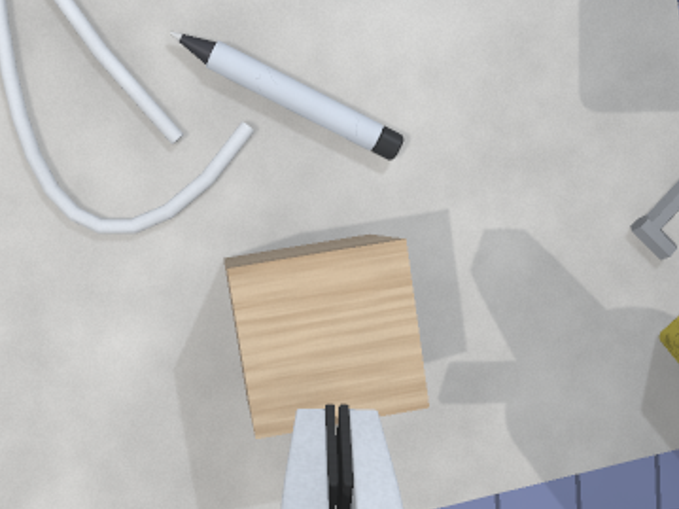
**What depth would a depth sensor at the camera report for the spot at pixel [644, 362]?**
32.8 centimeters.

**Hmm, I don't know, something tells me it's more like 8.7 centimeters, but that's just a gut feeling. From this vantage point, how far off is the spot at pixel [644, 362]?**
32.8 centimeters.

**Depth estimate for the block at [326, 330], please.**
24.8 centimeters.

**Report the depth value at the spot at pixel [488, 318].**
31.5 centimeters.

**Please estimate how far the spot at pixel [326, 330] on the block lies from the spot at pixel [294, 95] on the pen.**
9.3 centimeters.

